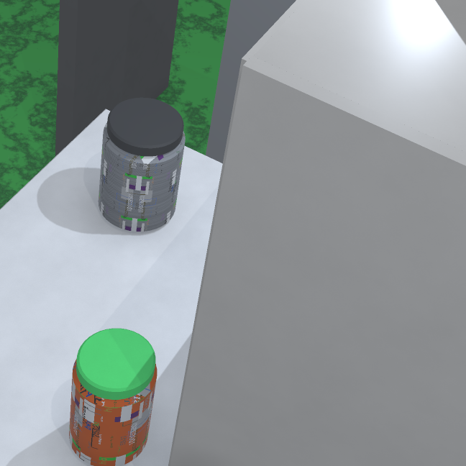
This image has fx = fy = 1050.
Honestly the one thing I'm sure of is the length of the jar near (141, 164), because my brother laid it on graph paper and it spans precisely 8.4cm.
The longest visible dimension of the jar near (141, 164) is 8.4cm.
